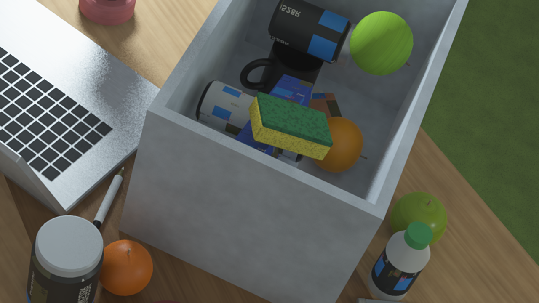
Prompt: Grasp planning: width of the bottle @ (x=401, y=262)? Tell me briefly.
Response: The bottle @ (x=401, y=262) measures 4.9 centimetres across.

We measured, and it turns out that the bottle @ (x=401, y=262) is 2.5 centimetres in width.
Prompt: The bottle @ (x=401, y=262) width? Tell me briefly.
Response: Measured across, the bottle @ (x=401, y=262) comes to 2.5 centimetres.

